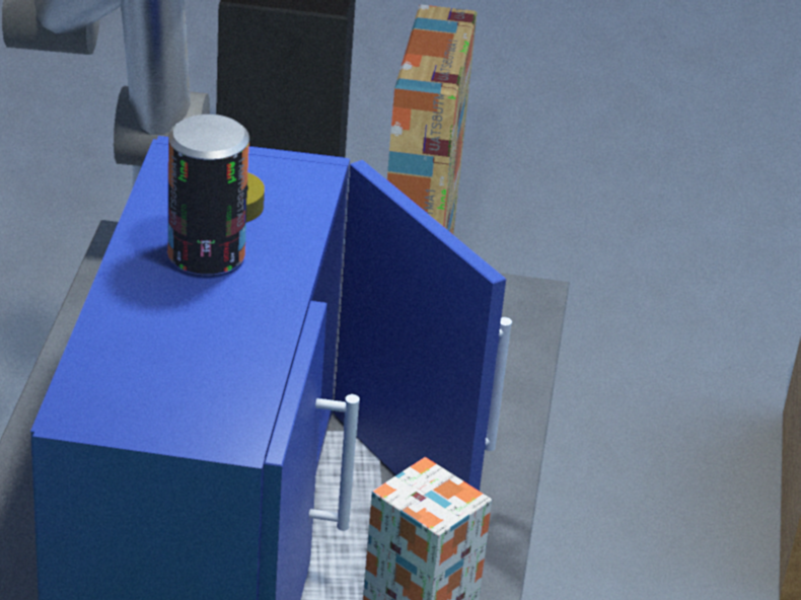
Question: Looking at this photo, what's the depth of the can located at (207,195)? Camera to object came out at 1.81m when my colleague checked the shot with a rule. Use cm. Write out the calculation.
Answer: Depth ≈ 181.0 cm (your figure)
No estimate is needed, so the answer is 181.0 cm.
